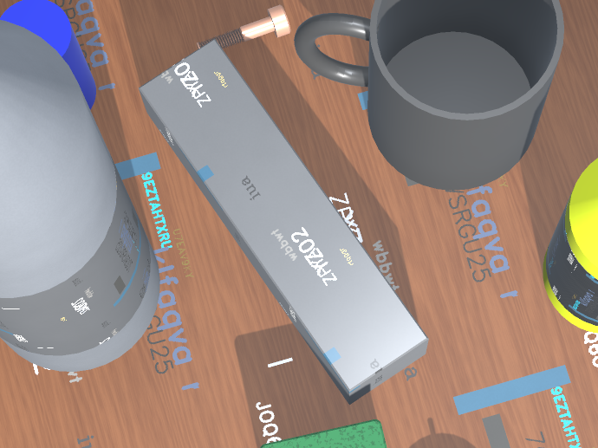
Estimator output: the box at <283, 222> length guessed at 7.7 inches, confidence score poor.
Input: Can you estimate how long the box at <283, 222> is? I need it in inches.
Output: 7.3 inches
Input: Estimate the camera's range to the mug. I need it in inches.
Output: 32.6 inches
